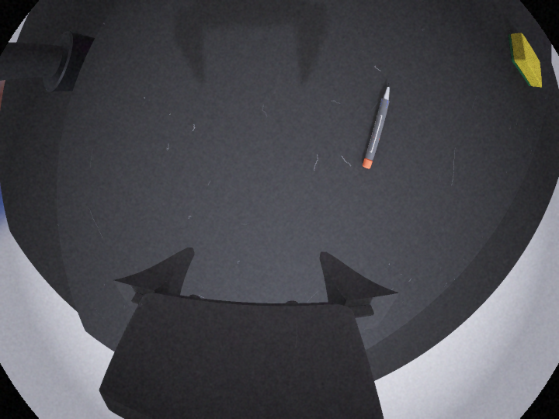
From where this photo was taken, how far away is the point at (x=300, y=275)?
231 millimetres
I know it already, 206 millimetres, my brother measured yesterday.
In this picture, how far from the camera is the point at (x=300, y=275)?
206 millimetres
